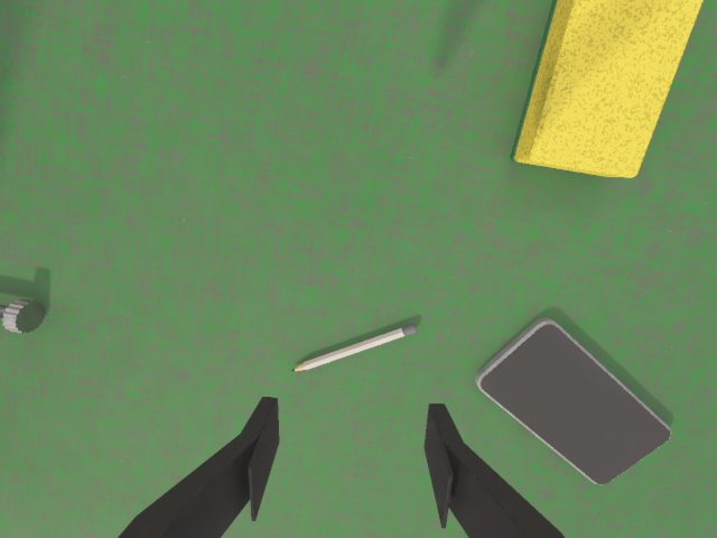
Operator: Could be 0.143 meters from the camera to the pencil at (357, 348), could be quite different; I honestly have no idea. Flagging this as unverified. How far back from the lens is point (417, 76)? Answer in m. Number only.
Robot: 0.211
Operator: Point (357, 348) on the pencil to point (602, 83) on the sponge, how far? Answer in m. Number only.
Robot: 0.221
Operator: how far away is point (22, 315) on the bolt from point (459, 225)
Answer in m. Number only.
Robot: 0.317
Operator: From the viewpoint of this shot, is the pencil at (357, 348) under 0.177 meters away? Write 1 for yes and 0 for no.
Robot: 0
